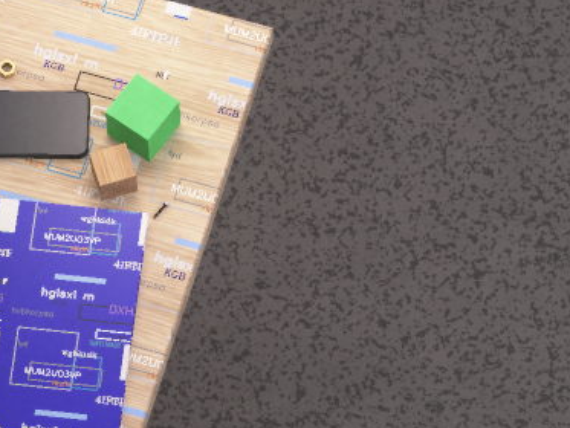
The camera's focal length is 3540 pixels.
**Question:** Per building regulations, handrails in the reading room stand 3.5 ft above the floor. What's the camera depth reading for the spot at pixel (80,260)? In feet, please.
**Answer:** 11.2 ft or so.

